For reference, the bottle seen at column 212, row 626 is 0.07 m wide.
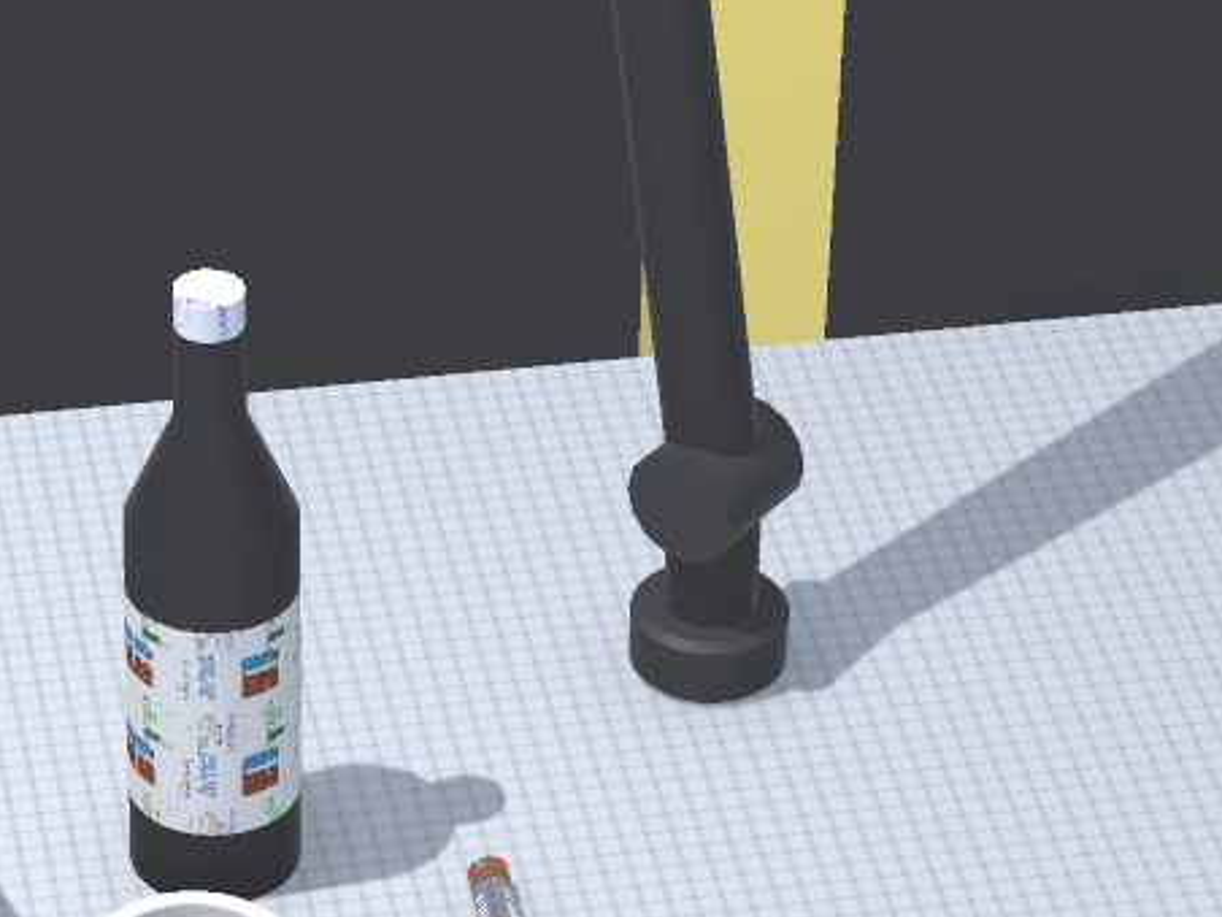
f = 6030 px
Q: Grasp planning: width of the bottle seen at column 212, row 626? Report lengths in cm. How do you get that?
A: True span = 7.0 cm (your figure)
There's nothing to calculate: the width is 7.0 cm.
